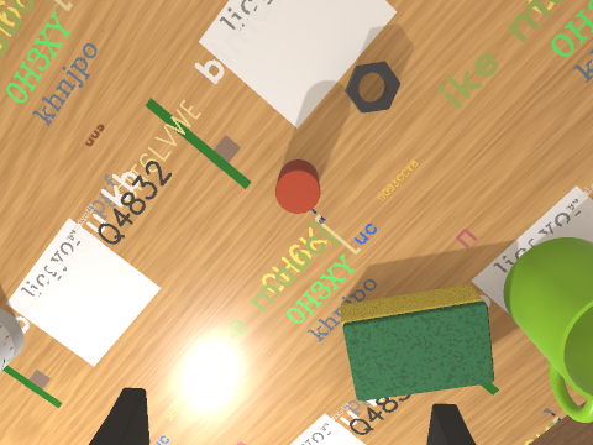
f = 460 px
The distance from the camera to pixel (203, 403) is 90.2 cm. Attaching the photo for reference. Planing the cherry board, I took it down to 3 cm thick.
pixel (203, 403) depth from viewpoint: 90.2 cm
